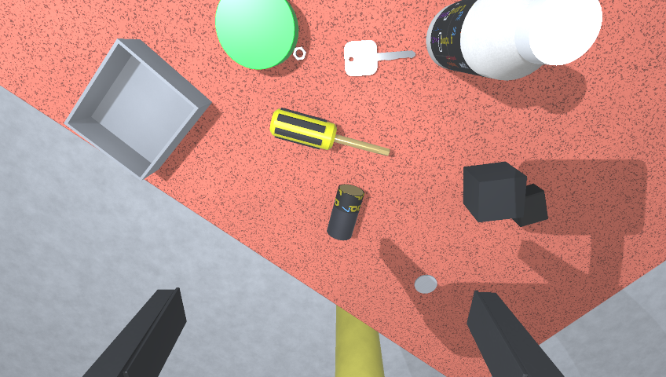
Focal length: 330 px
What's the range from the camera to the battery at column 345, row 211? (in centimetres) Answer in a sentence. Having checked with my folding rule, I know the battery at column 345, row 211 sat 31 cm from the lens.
The camera depth at the battery at column 345, row 211 is 31 cm.

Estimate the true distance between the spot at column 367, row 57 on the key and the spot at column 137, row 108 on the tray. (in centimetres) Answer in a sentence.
The segment joining the spot at column 367, row 57 on the key and the spot at column 137, row 108 on the tray has a length of 21.2 cm.

